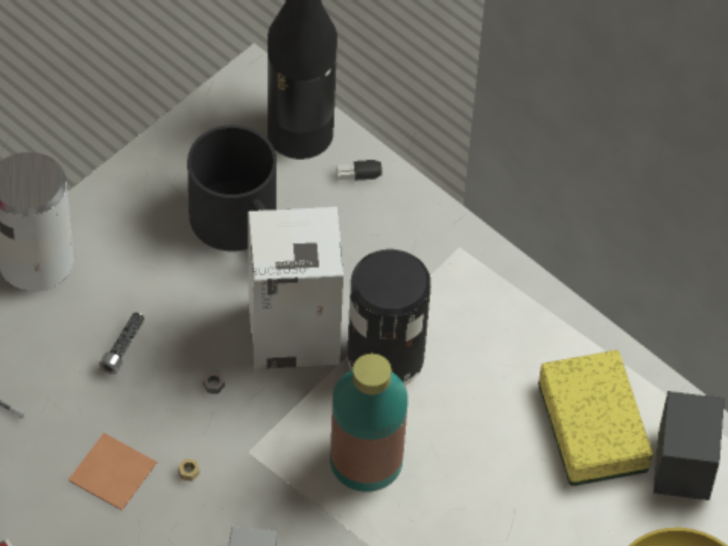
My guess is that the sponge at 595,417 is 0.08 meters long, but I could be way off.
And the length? 0.11 meters
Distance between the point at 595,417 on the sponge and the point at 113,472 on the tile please 0.4 meters
